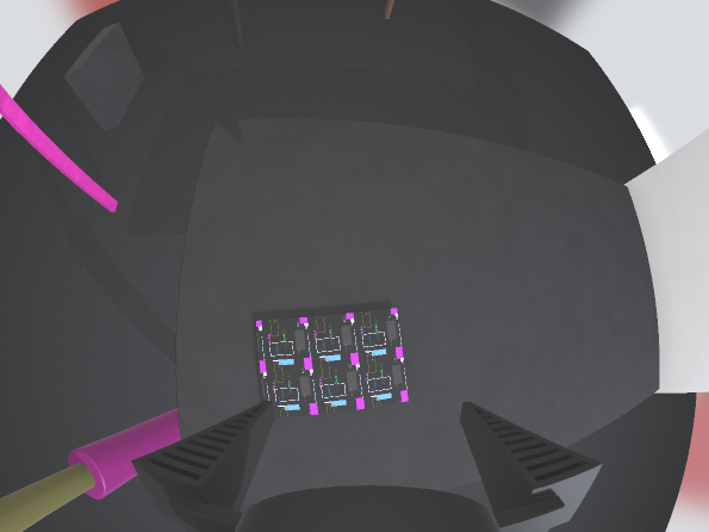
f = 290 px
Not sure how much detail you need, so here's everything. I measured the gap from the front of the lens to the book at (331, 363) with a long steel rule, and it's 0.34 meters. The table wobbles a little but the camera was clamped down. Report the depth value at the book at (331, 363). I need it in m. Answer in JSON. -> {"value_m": 0.34}
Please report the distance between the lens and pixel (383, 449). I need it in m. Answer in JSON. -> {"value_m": 0.326}
